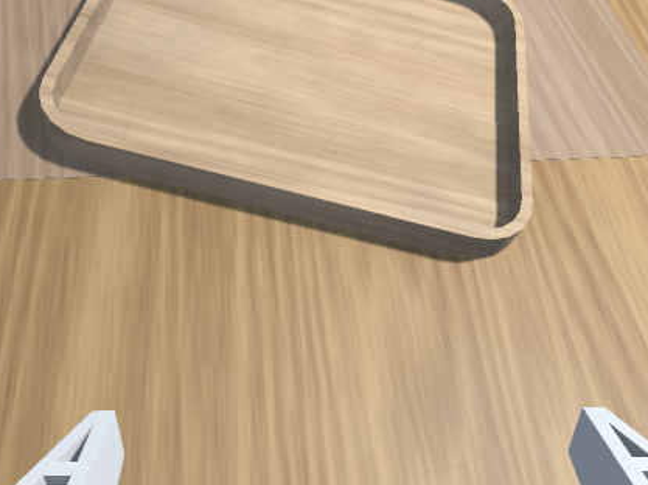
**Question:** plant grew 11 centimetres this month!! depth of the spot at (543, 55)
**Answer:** The depth is 40 centimetres.

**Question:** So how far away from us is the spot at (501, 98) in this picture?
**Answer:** The spot at (501, 98) sits about 36 centimetres away.

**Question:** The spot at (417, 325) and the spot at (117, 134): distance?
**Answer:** About 16 centimetres, straight-line.

